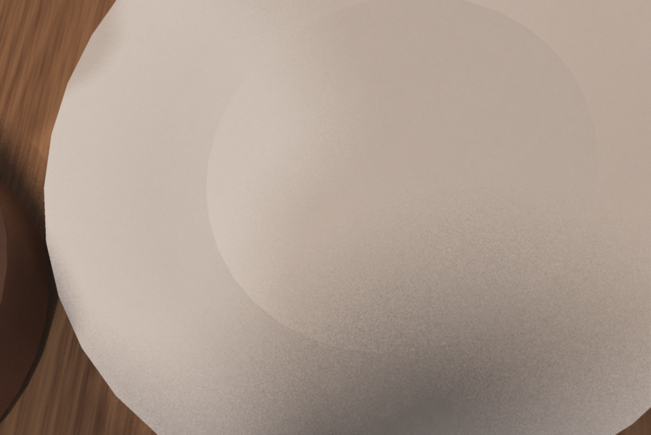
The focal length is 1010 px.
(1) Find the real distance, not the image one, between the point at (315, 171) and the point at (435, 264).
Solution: 5.1 centimetres
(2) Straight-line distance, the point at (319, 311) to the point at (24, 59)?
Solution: 15.6 centimetres
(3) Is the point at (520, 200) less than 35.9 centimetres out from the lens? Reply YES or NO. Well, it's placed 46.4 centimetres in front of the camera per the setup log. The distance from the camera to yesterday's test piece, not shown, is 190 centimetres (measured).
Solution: NO
